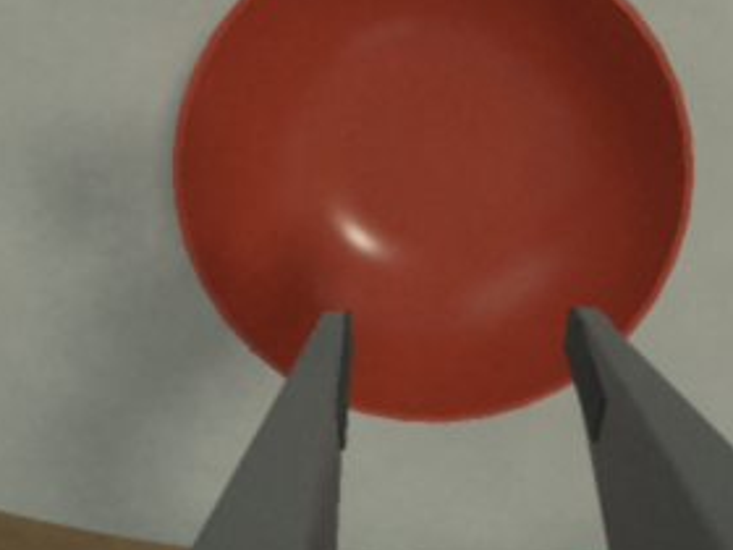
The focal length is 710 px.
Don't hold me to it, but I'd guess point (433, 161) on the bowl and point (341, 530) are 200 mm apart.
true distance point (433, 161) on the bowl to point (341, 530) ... 199 mm
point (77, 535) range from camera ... 1342 mm
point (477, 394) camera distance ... 259 mm
